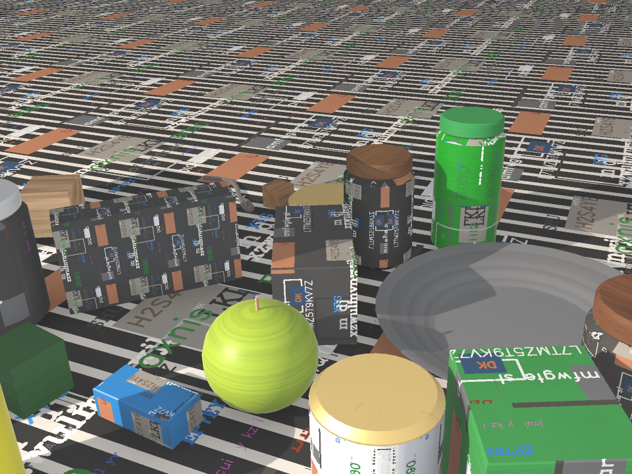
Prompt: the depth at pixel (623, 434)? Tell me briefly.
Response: Seen from the camera, pixel (623, 434) lies at a depth of 30.4cm.

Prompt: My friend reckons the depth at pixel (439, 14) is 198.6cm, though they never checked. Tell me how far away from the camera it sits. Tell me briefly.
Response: The camera is separated from pixel (439, 14) by 204.6cm.

